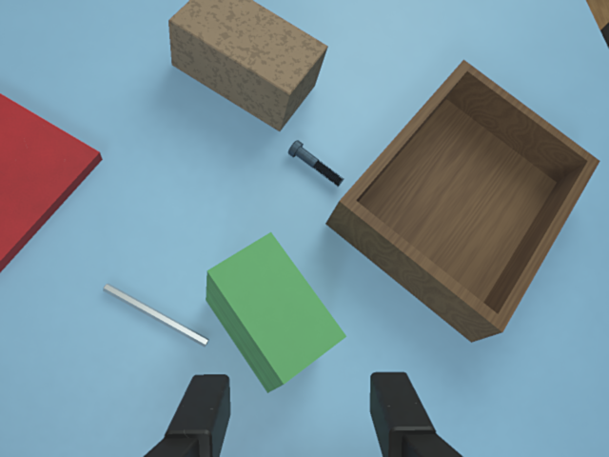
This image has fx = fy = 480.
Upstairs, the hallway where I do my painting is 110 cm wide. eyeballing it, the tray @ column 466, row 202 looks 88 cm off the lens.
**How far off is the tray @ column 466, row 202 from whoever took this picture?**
I'd say 36.7 cm.

